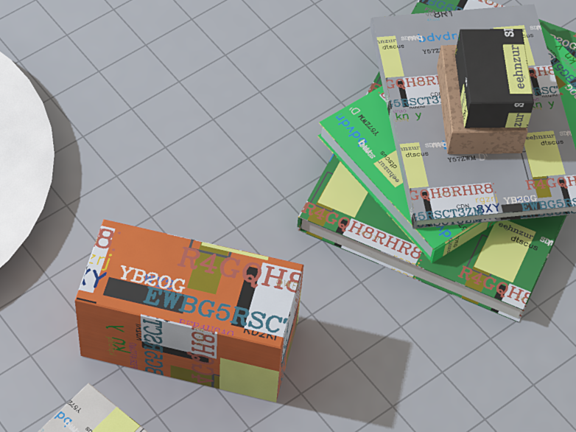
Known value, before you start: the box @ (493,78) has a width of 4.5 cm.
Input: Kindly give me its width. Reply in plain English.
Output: The box @ (493,78) measures 4.5 cm across.
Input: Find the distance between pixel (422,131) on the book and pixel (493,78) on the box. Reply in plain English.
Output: Straight-line distance, pixel (422,131) on the book to pixel (493,78) on the box: 6.7 cm.
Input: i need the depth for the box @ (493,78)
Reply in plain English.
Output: The box @ (493,78) sits 110.8 cm from the camera.
